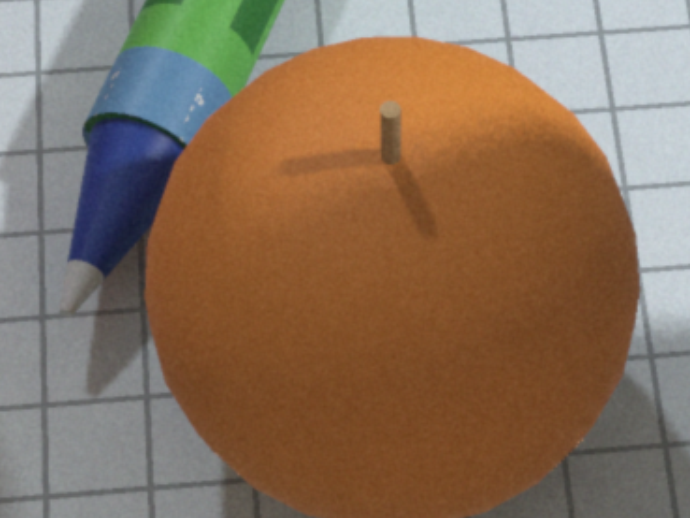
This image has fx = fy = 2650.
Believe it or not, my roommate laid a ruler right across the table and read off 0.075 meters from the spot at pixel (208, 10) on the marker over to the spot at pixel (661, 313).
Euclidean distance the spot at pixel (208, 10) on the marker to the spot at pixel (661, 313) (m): 0.075
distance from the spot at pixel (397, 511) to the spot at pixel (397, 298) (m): 0.03
